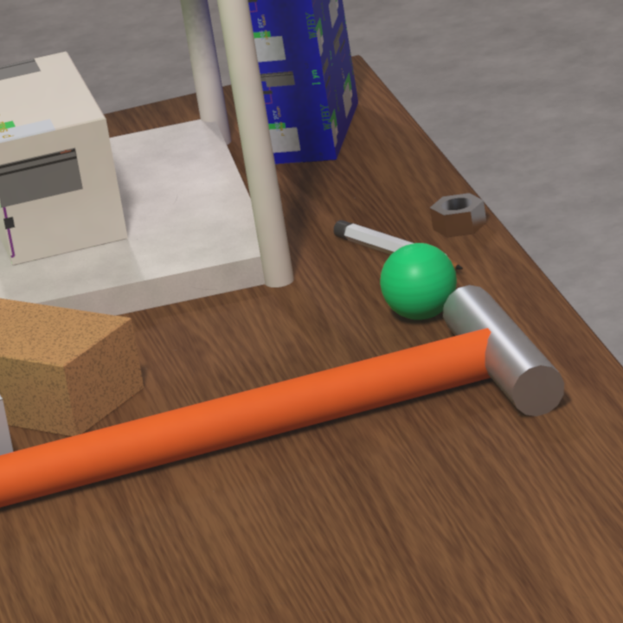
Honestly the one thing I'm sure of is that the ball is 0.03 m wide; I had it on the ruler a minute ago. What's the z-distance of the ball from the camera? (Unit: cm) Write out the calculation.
Real size ≈ 3.0 cm (given)
Endpoints: (386, 262), (447, 298)
Size in pixels = √((447 - 386)² + (298 - 262)²) = 71 px
Focal length ≈ 3800 px
Depth = focal length × real size / size in pixels = 3800 × 3.0 / 71 = 160.6 cm
